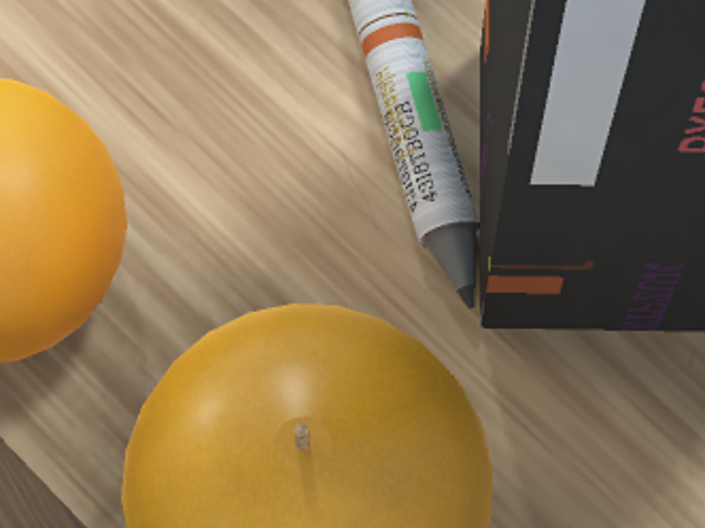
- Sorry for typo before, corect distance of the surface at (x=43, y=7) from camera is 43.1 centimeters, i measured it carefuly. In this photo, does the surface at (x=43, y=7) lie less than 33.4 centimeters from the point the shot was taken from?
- No.
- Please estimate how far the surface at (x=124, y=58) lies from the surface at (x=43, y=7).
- 2.1 centimeters.
